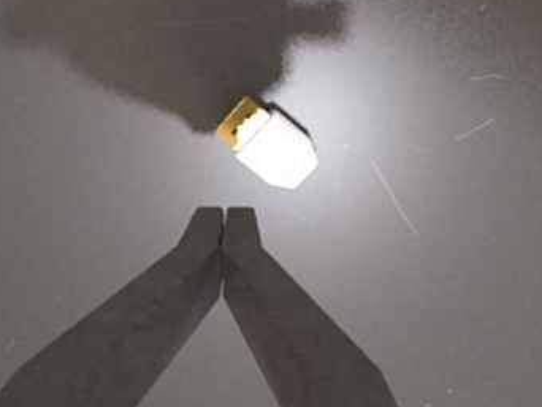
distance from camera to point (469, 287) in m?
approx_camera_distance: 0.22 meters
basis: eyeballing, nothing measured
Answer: 0.19 meters
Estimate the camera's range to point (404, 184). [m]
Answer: 0.18 meters
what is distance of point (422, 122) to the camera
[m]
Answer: 0.17 meters
